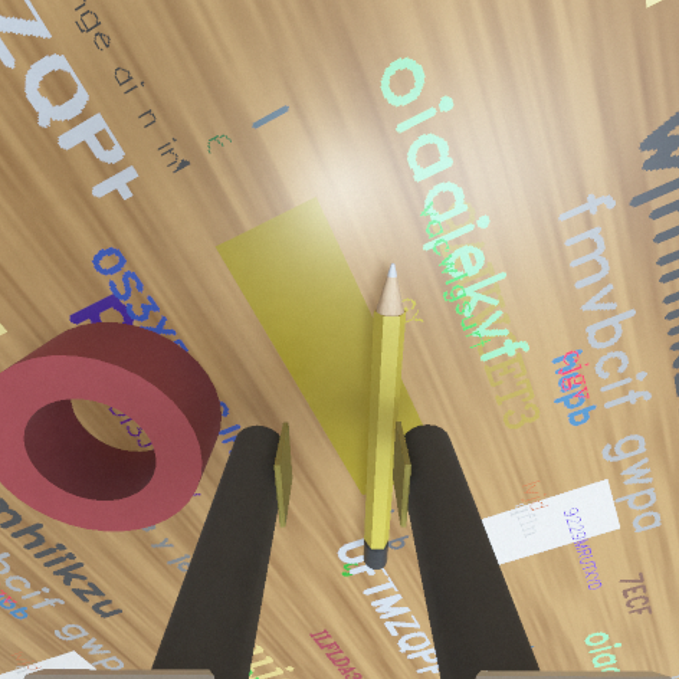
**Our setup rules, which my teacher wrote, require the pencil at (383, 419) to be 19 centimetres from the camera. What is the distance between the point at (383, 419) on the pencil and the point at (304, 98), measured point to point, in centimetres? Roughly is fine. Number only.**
8

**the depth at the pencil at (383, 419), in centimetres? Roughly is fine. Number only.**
11

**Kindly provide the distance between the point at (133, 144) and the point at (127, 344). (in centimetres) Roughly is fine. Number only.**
5

